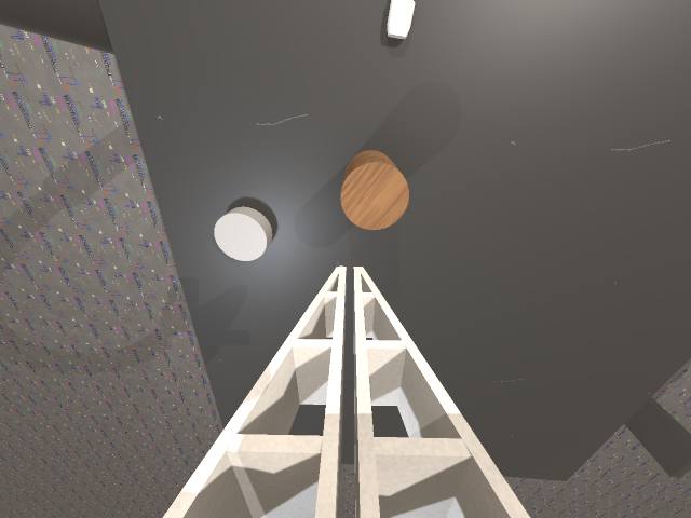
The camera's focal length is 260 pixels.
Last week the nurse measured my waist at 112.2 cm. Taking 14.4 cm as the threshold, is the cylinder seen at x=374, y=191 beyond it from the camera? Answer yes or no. Yes.
